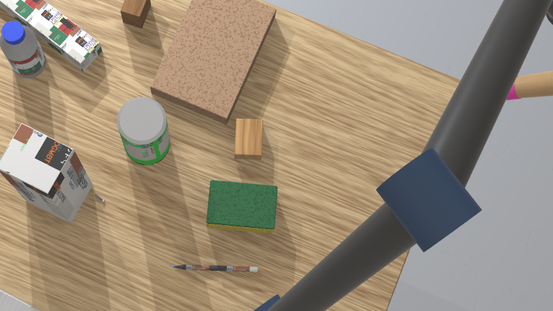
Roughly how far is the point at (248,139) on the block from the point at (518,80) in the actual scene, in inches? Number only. 14.7
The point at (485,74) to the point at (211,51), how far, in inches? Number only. 24.3
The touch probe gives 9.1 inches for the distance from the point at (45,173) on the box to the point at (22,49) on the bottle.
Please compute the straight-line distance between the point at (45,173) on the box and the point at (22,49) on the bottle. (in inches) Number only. 9.1
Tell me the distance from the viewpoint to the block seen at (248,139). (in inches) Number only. 51.7
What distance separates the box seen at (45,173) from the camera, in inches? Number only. 43.6
